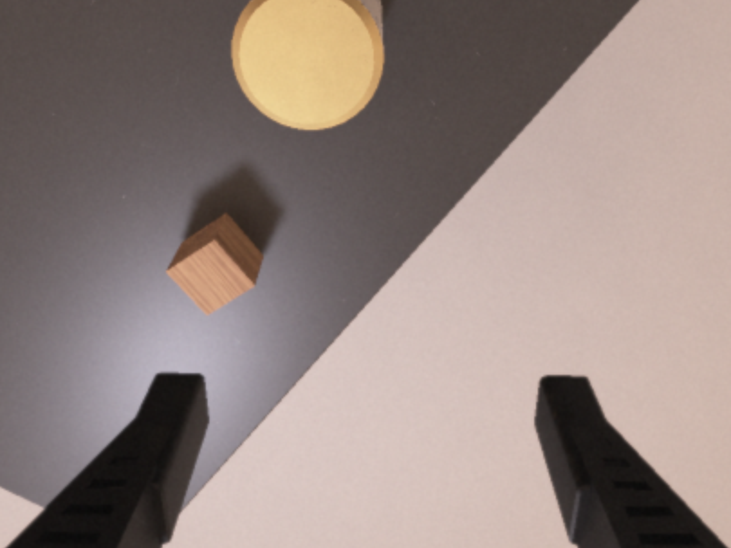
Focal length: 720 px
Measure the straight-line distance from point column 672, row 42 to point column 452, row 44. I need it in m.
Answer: 0.777
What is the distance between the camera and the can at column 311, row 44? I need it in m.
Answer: 0.301
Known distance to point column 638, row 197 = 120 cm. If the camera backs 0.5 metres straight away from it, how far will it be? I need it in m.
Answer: 1.7
